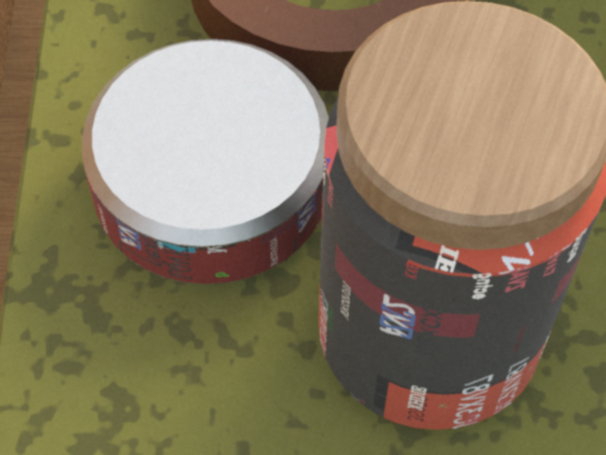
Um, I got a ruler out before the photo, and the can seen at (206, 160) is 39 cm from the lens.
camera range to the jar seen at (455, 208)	28 cm
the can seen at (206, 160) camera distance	39 cm
